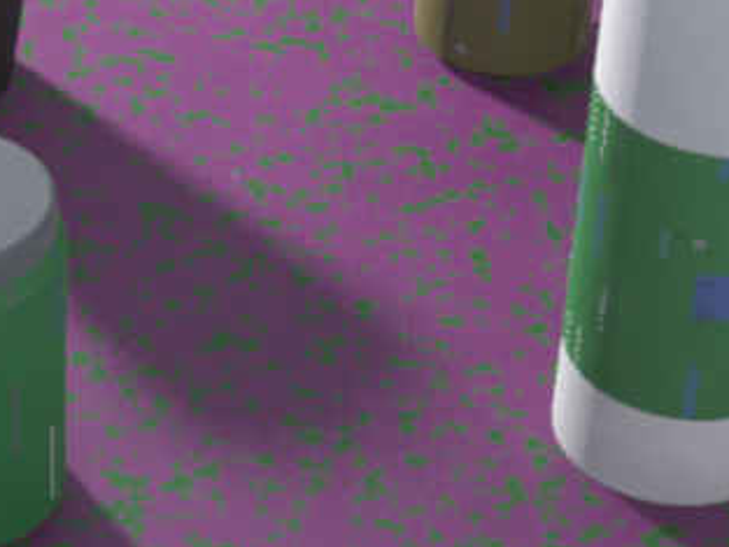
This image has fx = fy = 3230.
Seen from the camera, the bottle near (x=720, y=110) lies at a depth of 107 centimeters.
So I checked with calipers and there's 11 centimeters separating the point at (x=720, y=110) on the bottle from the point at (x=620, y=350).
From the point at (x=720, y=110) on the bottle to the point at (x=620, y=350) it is 11 centimeters.
